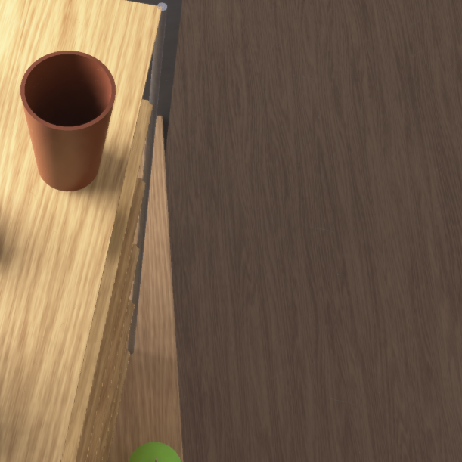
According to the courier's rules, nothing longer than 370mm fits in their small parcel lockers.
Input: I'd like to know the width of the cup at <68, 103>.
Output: 58mm
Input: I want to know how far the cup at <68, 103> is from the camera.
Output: 1072mm
